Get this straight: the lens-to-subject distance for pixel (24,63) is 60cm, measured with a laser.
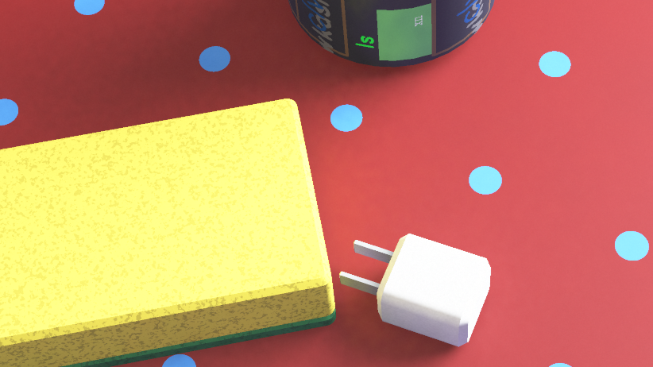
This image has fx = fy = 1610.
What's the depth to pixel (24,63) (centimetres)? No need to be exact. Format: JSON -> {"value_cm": 60}
